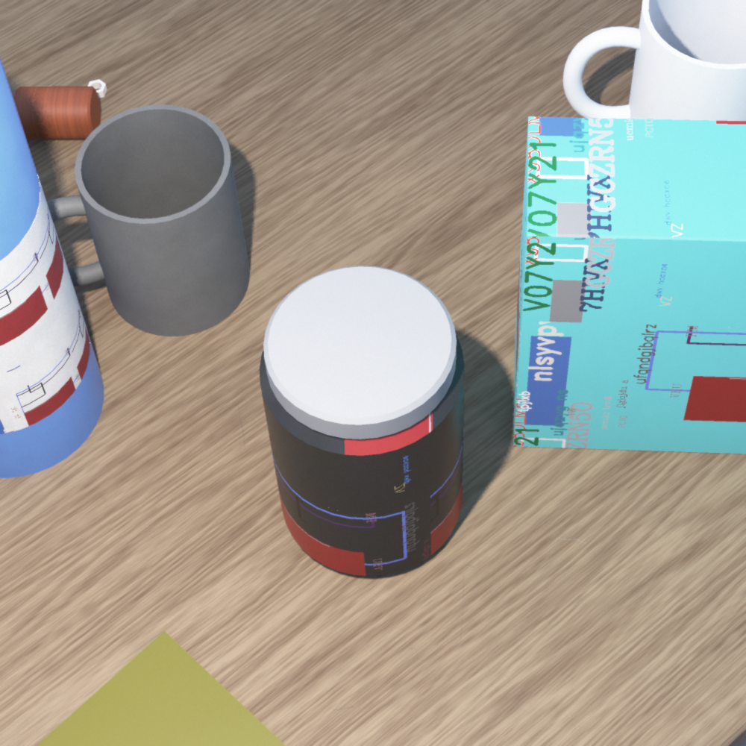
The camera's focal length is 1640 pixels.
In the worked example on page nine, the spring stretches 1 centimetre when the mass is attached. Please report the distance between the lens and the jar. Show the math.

Actual size: about 8.3 cm
Opposite edges: (266, 420), (462, 420)
Size in pixels = 462 - 266 = 196 px
Depth = focal length * actual size / size in pixels = 1640 * 8.3 / 196 = 69.4 cm
